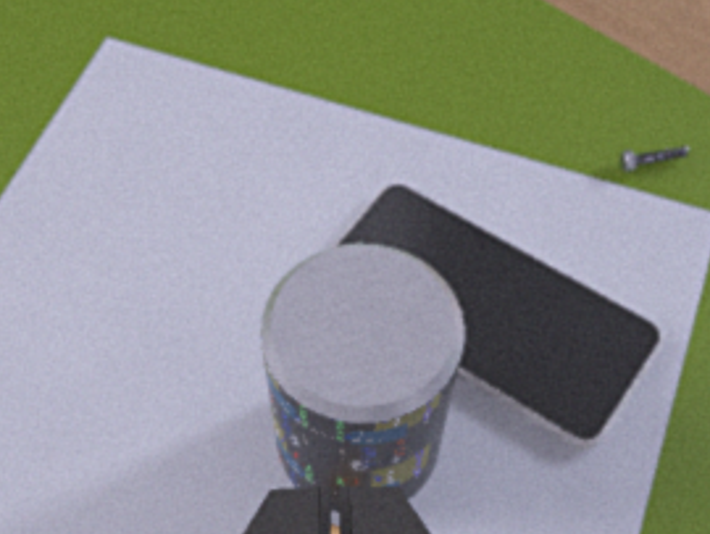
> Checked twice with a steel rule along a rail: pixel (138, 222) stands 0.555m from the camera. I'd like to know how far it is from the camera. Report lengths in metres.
0.555m.
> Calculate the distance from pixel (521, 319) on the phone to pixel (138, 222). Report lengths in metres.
Approx. 0.217m.
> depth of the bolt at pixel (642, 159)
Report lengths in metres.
Approx. 0.572m.
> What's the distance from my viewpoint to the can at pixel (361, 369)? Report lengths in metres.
Approx. 0.375m.
